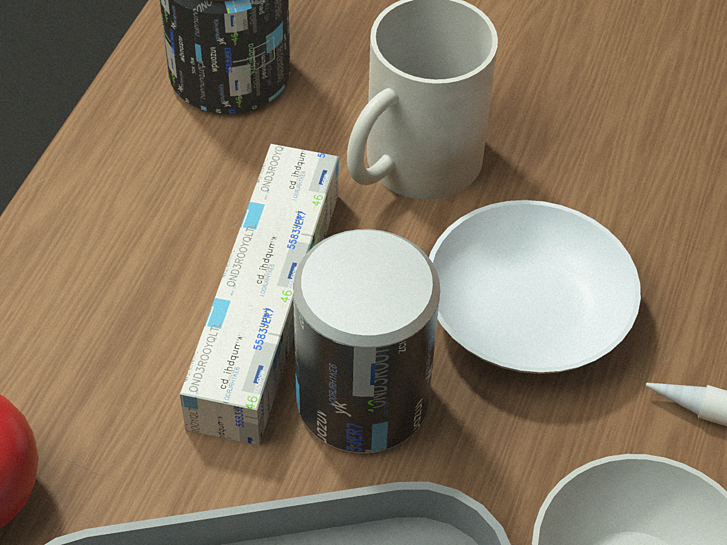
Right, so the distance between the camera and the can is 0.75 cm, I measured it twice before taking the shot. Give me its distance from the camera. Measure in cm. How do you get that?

0.75 cm can't be right, so I'll go by the picture.
Physical size ~ 7.2 cm
Edge pixels: (294, 341), (434, 341)
Size in pixels = 434 - 294 = 140 px
Focal length ~ 1470 px
Distance from the camera = focal length * physical size / size in pixels = 1470 * 7.2 / 140 = 75.6 cm
